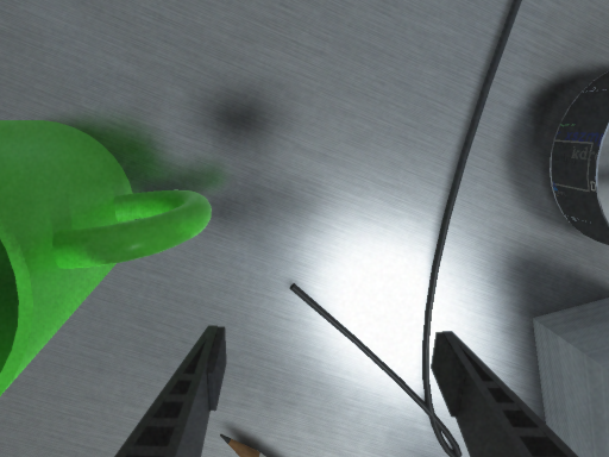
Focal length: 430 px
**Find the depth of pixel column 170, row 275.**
19.2 centimeters.

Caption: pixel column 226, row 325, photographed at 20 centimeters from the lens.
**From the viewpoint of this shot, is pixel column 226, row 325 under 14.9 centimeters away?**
No.

